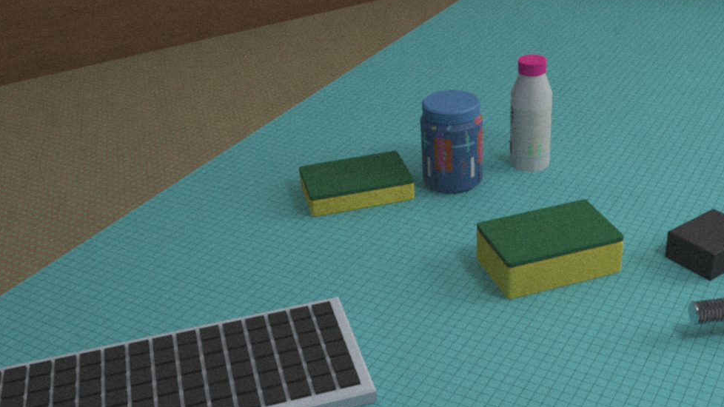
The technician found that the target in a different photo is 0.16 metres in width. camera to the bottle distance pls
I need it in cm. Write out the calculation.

Actual size ≈ 4.4 cm
Opposite edges: (510, 112), (551, 113)
Size in pixels = sqrt((551 - 510)^2 + (113 - 112)^2) = 41 px
Focal length ≈ 890 px
Depth = focal length * actual size / size in pixels = 890 * 4.4 / 41 = 95.5 cm
